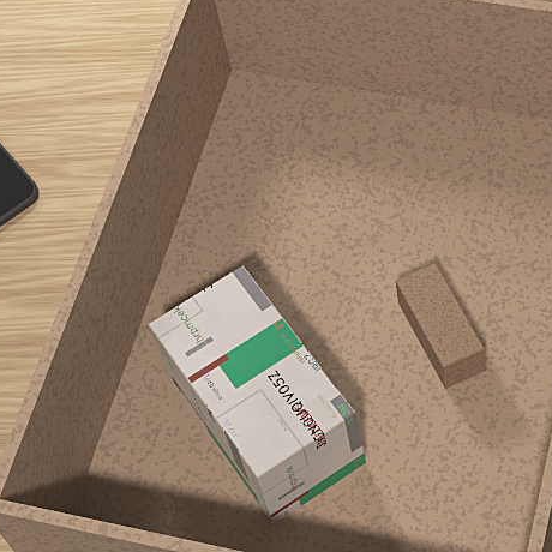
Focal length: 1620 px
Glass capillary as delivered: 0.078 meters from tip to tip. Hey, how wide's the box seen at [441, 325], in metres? Something like 0.033 meters.
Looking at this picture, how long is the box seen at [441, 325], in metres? It measures roughly 0.075 meters.
